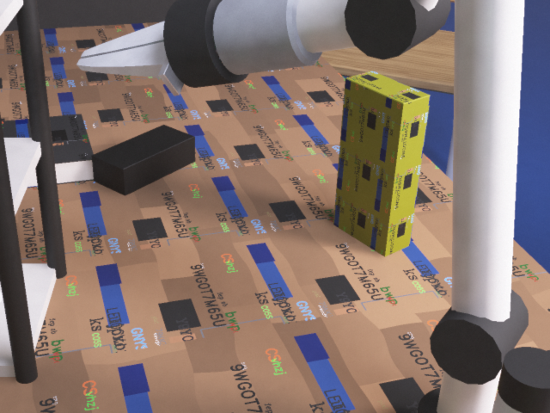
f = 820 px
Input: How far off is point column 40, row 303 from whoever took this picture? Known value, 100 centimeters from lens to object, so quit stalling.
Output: That's 100 centimeters.
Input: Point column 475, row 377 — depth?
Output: The camera is 74.5 centimeters from point column 475, row 377.
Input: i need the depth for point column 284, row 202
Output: 127.1 centimeters.
